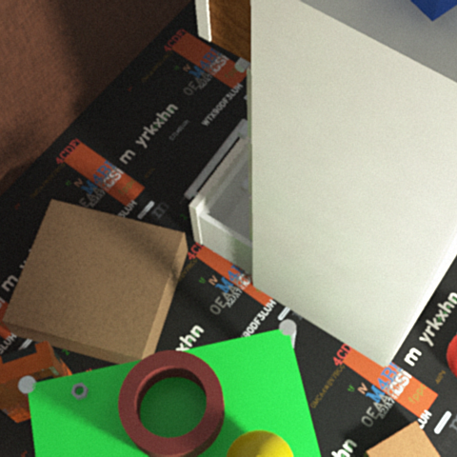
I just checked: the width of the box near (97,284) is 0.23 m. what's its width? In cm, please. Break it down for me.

Actual span = 23.0 cm (from the question)
Answer: 23.0 cm
